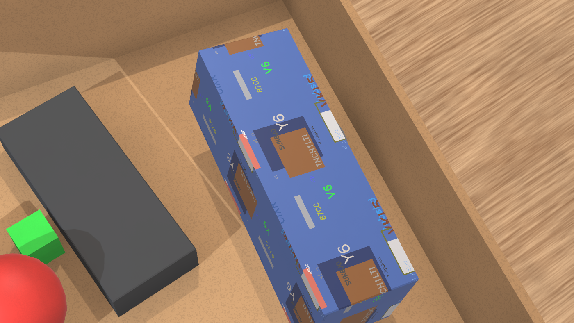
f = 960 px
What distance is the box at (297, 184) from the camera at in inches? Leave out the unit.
25.6
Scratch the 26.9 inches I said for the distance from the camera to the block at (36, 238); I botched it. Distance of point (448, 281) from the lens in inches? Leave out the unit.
28.3
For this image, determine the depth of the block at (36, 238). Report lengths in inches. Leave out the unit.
28.2
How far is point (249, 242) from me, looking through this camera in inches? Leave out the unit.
29.4
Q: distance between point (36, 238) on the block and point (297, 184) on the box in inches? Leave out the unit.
8.2
